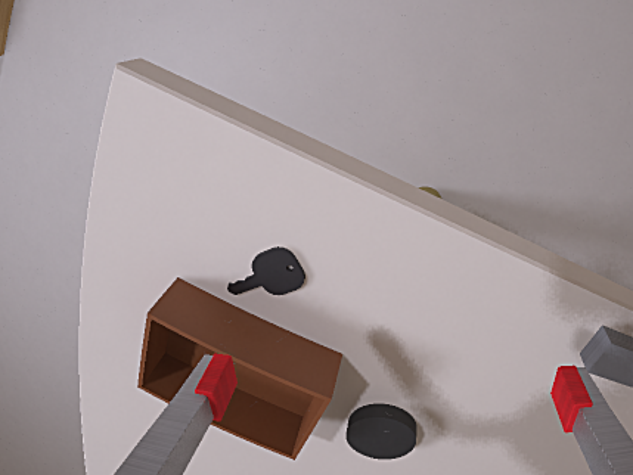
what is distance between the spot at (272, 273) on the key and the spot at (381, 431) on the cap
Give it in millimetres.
About 131 mm apart.
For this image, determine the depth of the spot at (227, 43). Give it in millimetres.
It's about 1106 mm away.
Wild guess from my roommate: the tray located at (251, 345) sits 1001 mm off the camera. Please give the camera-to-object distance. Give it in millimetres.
Somewhere near 262 mm.
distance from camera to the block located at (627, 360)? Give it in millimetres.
224 mm or so.
